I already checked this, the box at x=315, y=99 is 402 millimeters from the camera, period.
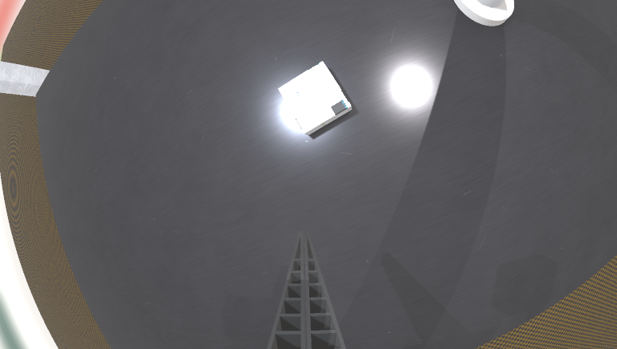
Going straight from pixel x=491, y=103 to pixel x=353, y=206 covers 299 millimeters.
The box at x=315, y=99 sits 402 millimeters from the camera.
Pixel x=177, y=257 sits 519 millimeters from the camera.
